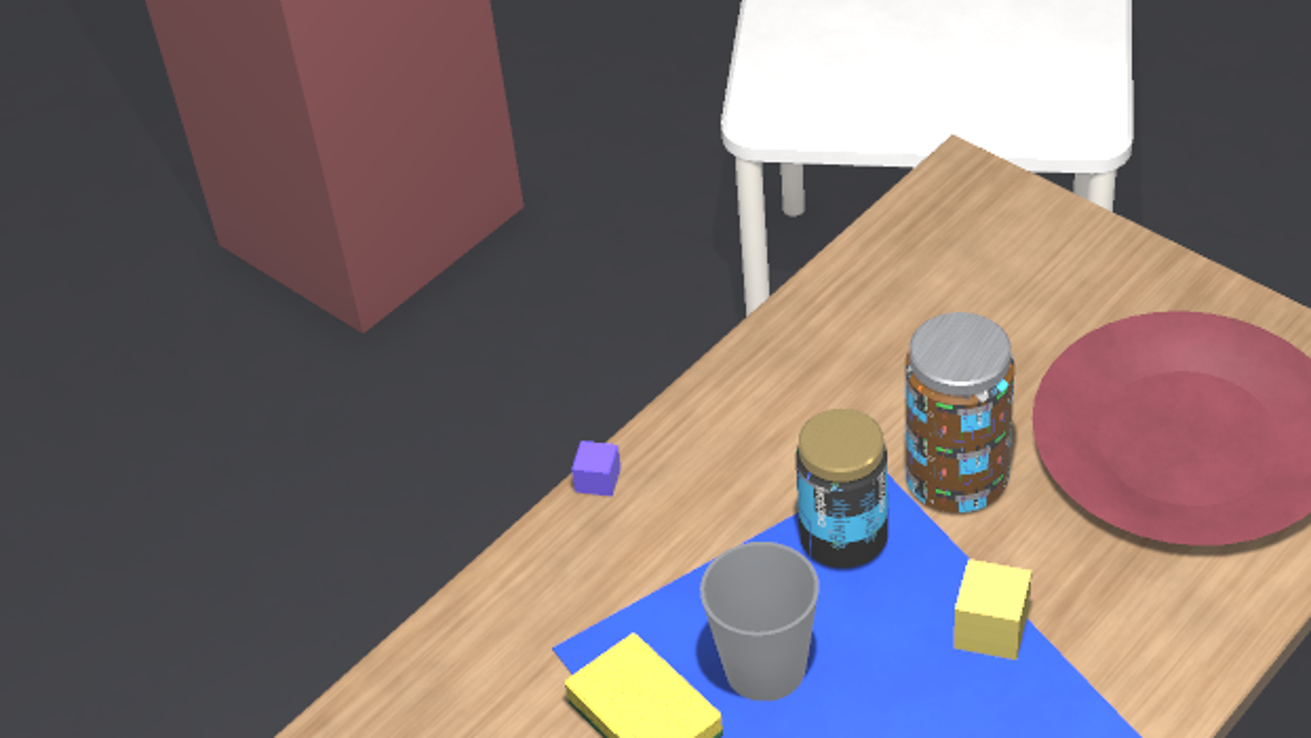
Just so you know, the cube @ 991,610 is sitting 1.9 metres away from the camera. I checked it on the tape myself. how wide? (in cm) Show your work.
Depth = 190.0 cm (from the question)
Edges: (958, 603), (1026, 615)
Span in pixels = √((1026 - 958)² + (615 - 603)²) = 69 px
Focal length ≈ 2310 px
True span = depth × span in pixels / focal length = 190.0 × 69 / 2310 = 5.7 cm
